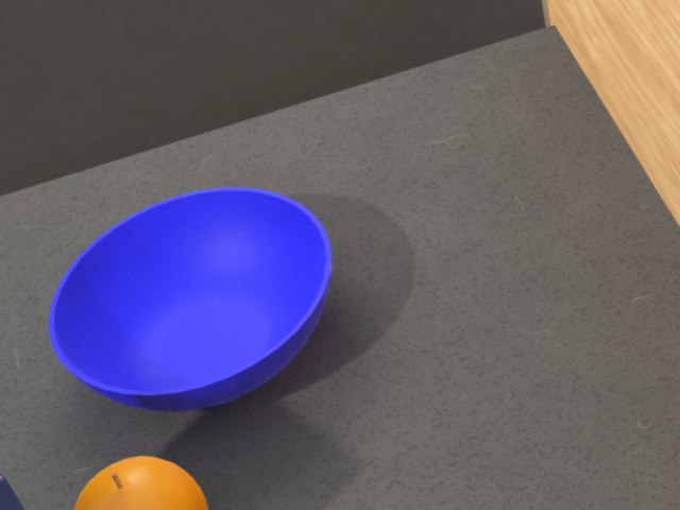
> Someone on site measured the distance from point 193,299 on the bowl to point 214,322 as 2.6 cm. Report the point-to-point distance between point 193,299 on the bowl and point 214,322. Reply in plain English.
According to the information above, 2.6 cm.
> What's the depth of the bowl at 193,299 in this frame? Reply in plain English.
82.8 cm.
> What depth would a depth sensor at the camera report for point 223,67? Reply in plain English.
The camera is 106.9 cm from point 223,67.
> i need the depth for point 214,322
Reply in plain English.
81.1 cm.
